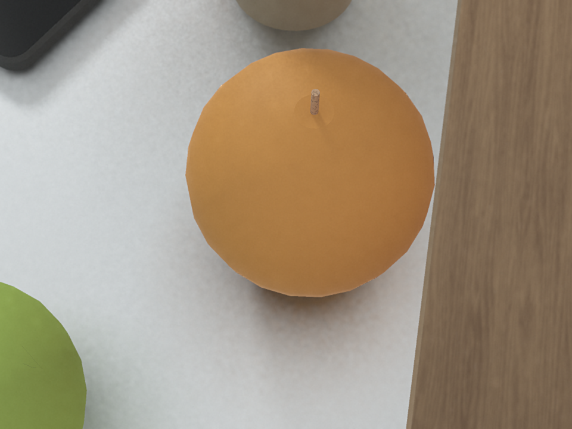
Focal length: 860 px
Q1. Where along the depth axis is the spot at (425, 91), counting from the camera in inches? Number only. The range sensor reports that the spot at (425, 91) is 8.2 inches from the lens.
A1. 8.2

